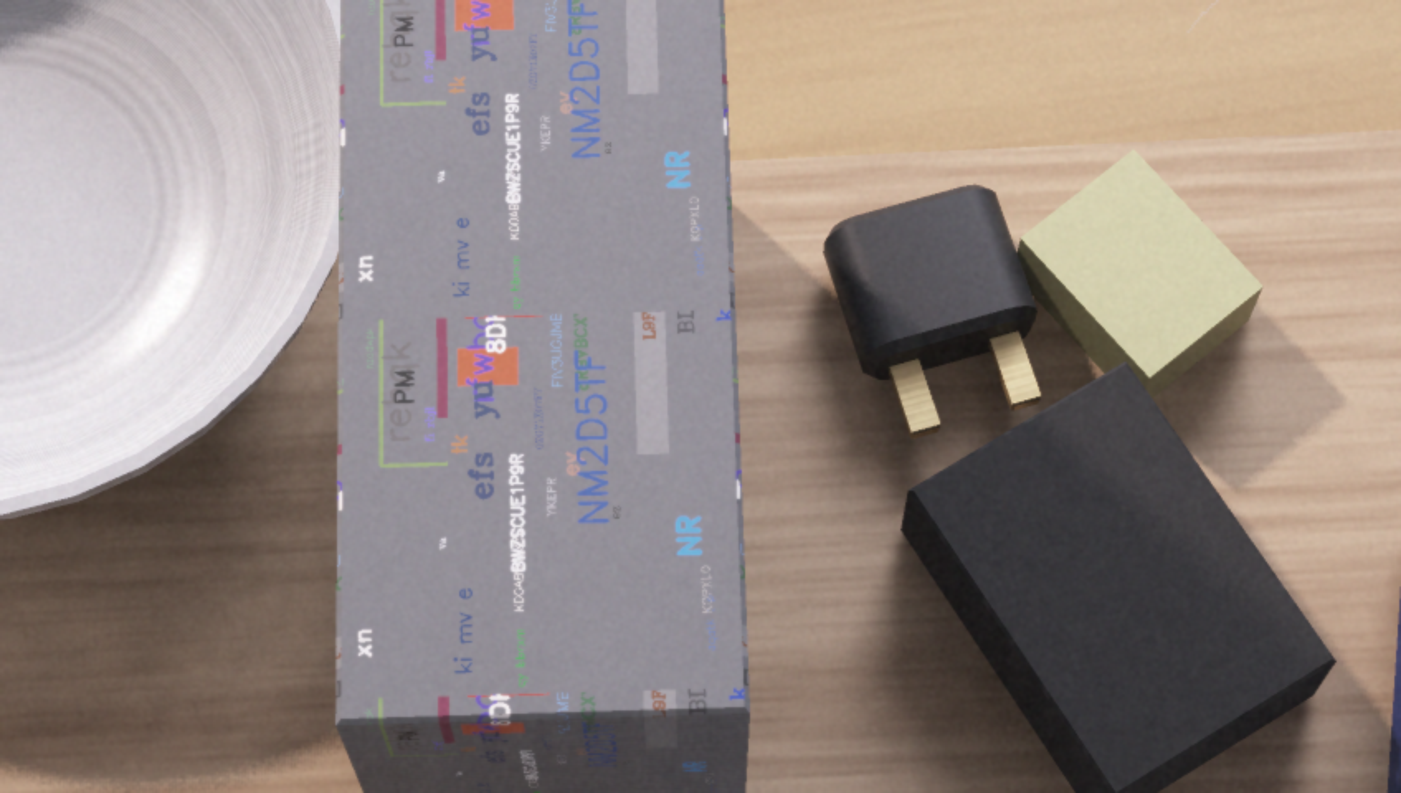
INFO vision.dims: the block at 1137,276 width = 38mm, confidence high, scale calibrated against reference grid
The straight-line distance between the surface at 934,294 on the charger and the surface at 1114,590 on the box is 66mm.
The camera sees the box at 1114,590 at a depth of 592mm.
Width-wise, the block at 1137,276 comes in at 38mm.
